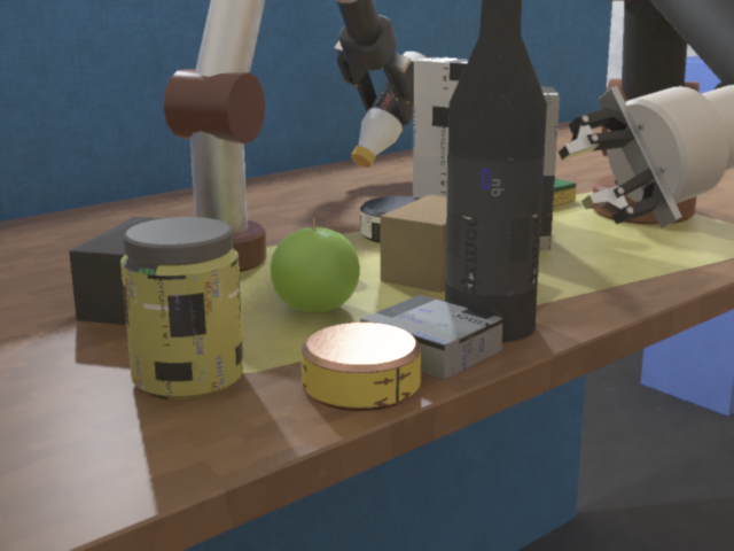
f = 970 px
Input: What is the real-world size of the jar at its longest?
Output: 131 mm.
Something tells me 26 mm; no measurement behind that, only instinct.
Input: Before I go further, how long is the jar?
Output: 131 mm.
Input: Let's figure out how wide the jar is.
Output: 80 mm.
